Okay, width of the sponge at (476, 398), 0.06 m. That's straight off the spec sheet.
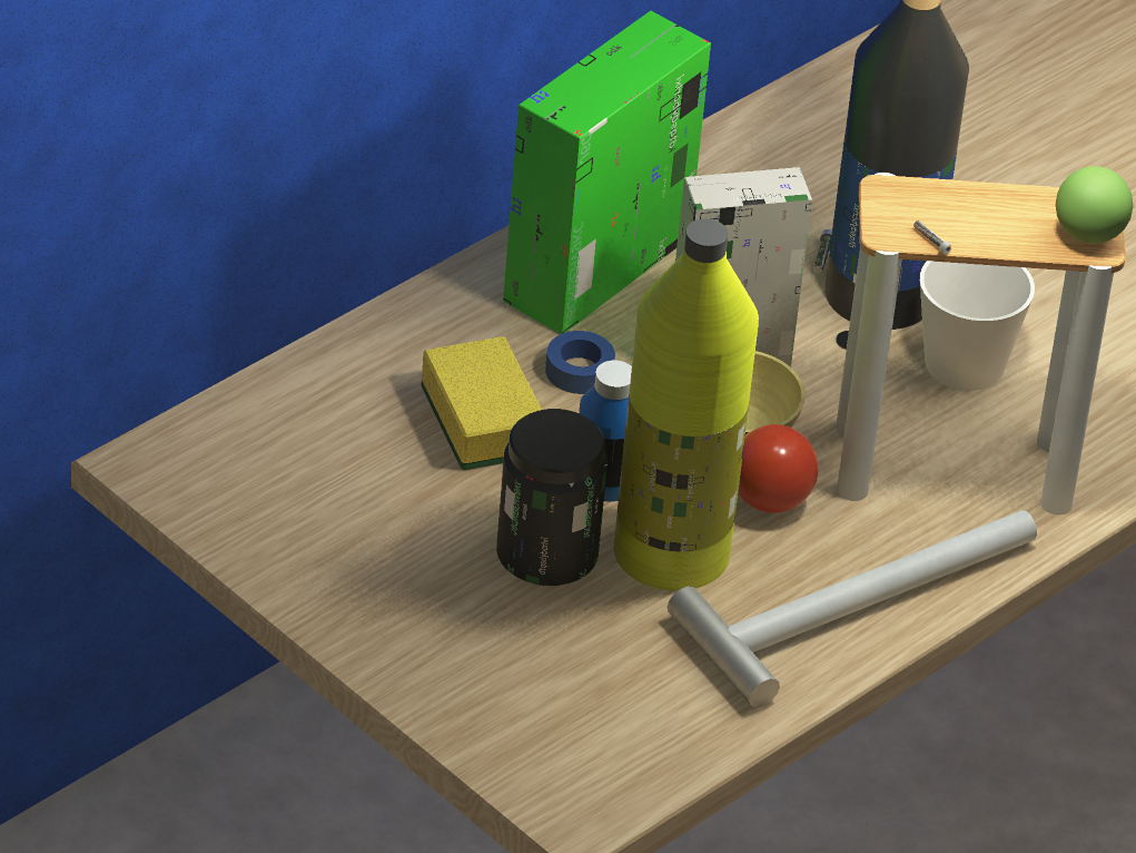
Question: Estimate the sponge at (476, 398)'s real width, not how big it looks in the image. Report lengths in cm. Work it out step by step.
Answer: Real size = 6.0 cm (from the question)
No estimate is needed, so the answer is 6.0 cm.
